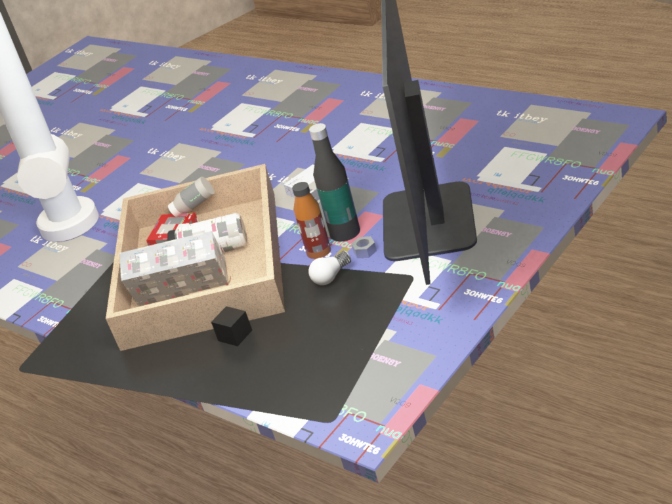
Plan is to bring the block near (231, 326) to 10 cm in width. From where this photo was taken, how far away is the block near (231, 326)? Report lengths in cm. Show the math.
Real size ≈ 6.1 cm
Opposite edges: (218, 314), (245, 338)
Size in the image = √((245 − 218)² + (338 − 314)²) = 36 px
Focal length ≈ 1040 px
Depth = focal length × real size / size in the image = 1040 × 6.1 / 36 = 176.2 cm
